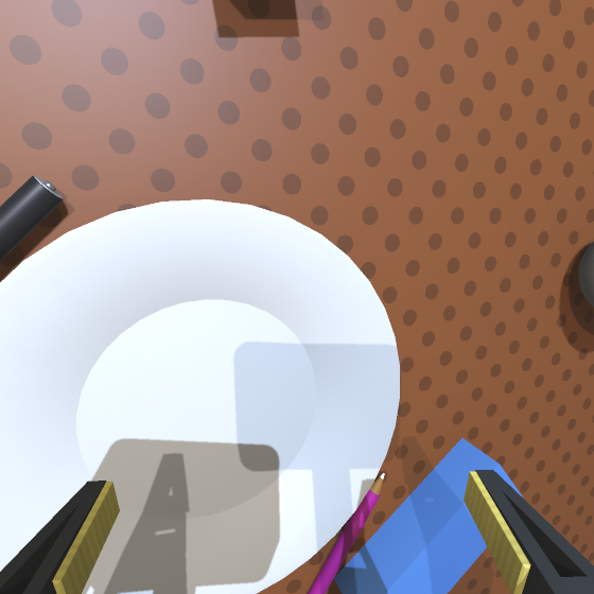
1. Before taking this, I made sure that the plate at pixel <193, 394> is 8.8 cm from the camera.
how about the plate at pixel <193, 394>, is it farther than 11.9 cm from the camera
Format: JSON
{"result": false}
